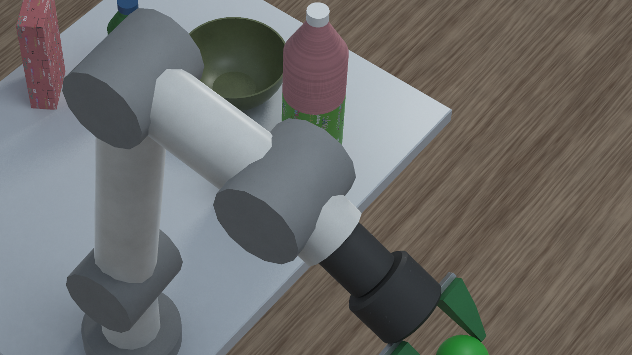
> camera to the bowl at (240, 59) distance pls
2.21 m.
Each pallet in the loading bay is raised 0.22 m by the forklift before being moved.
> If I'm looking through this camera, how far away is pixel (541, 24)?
3.19 m.
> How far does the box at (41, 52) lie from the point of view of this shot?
2.05 m.
